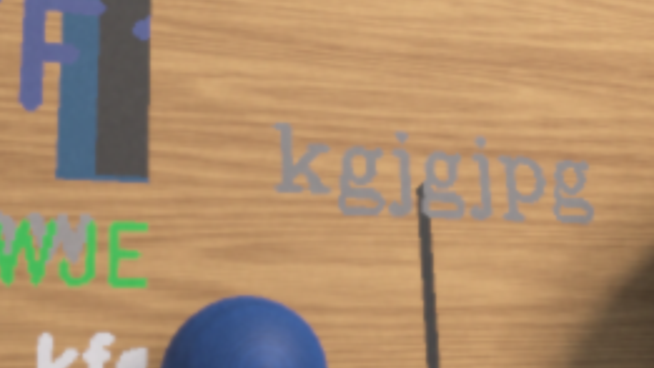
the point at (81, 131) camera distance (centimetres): 22.3
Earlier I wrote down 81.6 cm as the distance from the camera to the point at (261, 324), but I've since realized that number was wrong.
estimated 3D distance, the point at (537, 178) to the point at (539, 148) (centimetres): 0.8
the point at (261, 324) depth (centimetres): 19.4
